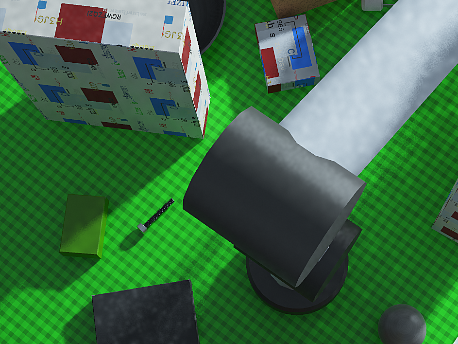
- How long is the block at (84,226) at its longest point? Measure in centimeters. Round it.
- My estimate is 7 cm.
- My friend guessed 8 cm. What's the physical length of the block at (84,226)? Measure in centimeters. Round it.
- 7 cm.
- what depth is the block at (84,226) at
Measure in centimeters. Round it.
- It's about 120 cm away.
